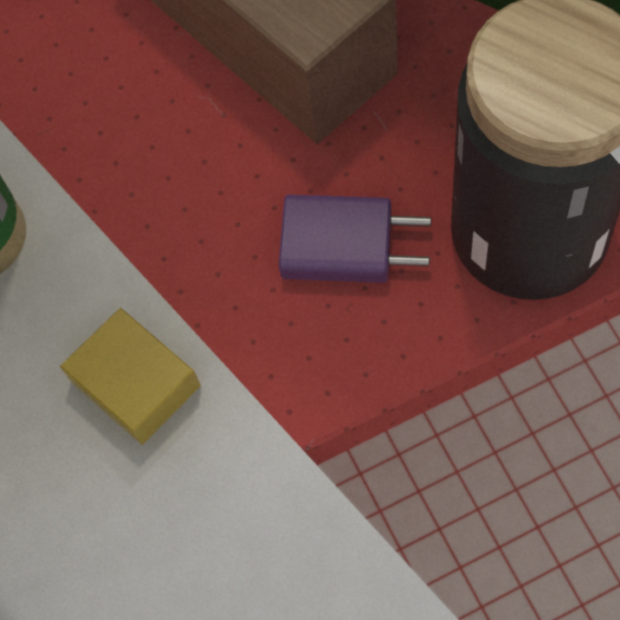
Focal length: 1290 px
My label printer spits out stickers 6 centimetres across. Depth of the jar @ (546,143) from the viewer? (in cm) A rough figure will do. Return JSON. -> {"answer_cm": 43}
